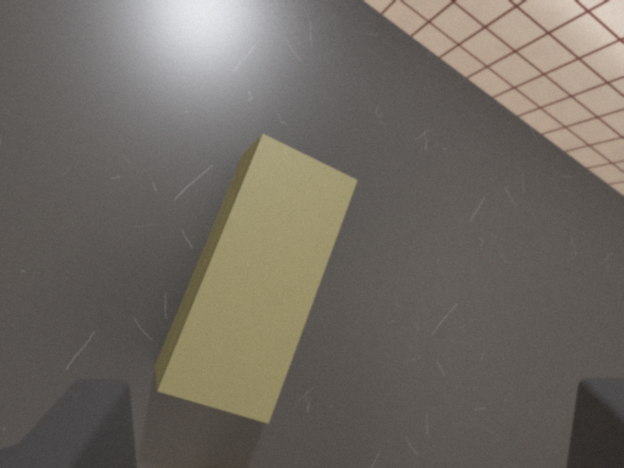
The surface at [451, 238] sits 293 millimetres from the camera.
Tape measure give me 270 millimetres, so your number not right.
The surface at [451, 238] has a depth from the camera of 270 millimetres.
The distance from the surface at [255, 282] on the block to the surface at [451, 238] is 133 millimetres.
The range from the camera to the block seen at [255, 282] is 188 millimetres.
